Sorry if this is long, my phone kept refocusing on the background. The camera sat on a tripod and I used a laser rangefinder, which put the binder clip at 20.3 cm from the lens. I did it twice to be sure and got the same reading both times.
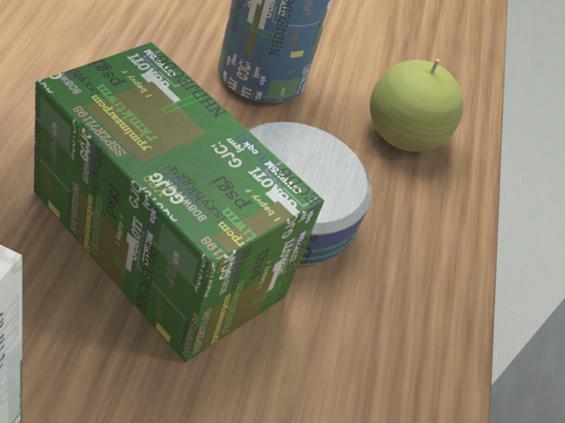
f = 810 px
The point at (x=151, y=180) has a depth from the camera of 35.4 cm.
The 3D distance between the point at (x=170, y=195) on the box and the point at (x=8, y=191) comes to 12.7 cm.
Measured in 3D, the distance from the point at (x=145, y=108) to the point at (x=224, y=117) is 3.8 cm.
